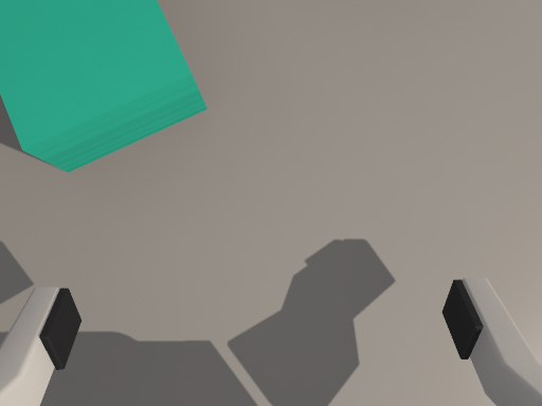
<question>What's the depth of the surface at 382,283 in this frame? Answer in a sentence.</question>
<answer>Seen from the camera, the surface at 382,283 lies at a depth of 158 millimetres.</answer>
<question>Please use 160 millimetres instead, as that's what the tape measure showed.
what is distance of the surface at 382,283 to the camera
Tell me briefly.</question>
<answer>The depth at the surface at 382,283 is 160 millimetres.</answer>
